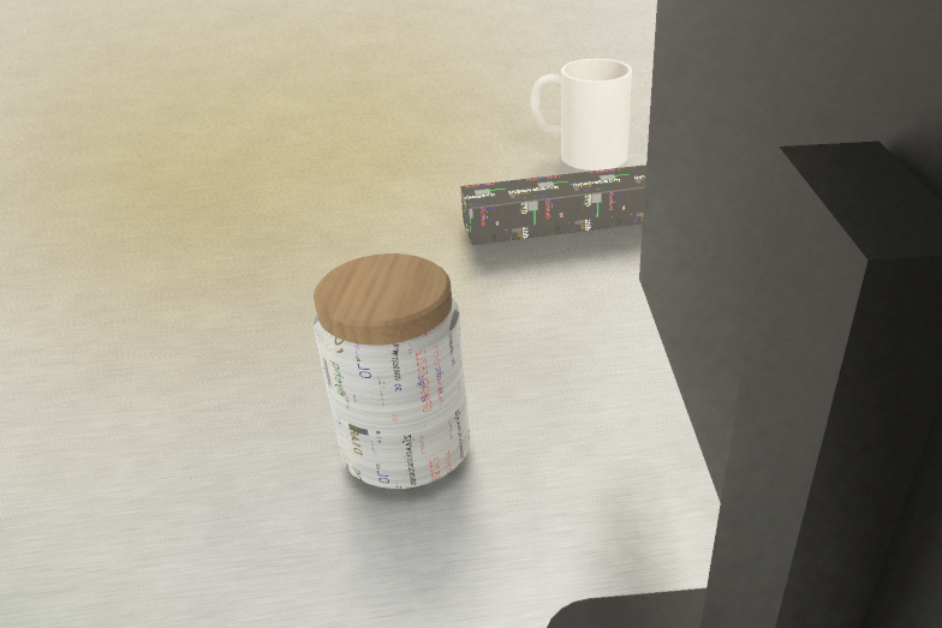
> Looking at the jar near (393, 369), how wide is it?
7.5 centimetres.
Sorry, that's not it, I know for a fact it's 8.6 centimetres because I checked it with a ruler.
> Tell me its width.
8.6 centimetres.
